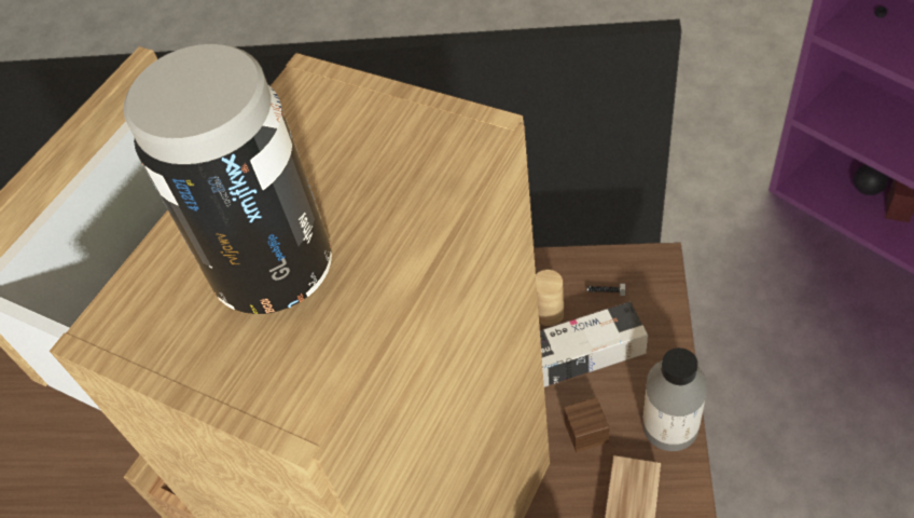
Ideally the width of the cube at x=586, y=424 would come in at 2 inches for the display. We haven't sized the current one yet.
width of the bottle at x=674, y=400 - 2 inches
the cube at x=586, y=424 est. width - 1.4 inches
